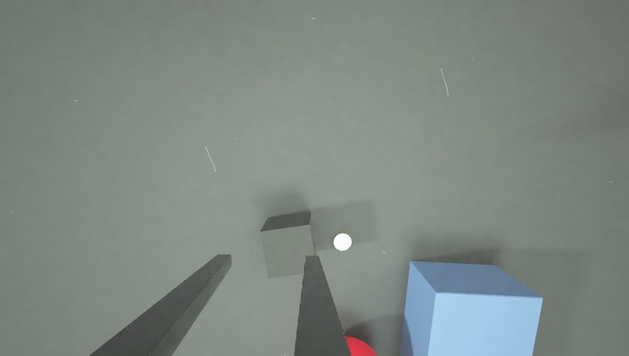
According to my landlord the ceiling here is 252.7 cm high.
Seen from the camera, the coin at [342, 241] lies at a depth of 27.4 cm.
